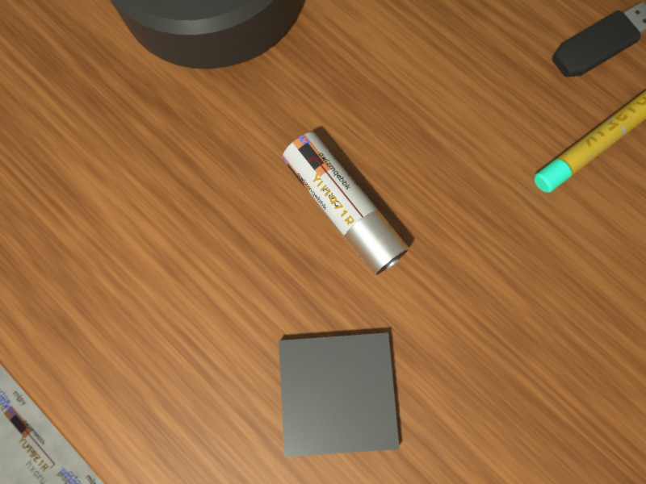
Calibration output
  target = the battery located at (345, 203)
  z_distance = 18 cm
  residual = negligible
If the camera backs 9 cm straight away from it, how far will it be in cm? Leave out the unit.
27
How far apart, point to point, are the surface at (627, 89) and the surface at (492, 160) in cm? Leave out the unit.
5.7
